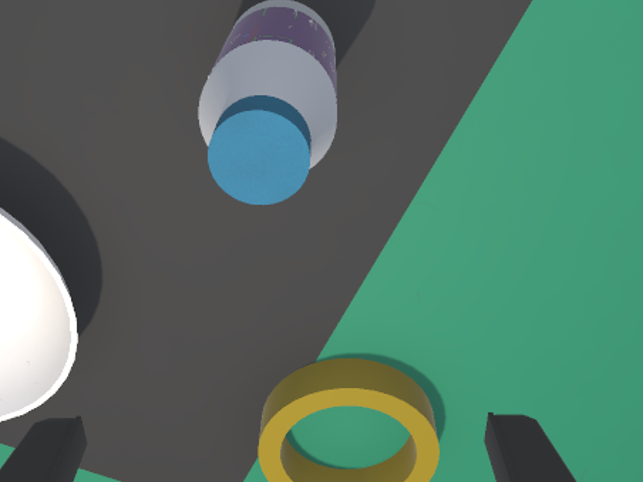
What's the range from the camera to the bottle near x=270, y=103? Approximately 20 cm.
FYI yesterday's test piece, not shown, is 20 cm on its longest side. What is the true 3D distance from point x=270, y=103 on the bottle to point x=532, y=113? Approximately 15.4 cm.
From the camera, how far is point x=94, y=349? Approximately 37.9 cm.
